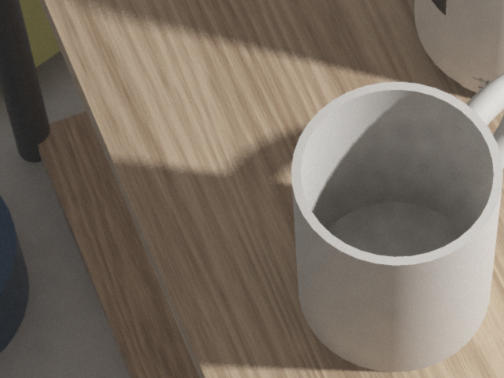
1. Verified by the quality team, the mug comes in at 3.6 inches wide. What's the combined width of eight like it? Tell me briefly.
That comes to 28.8 inches.
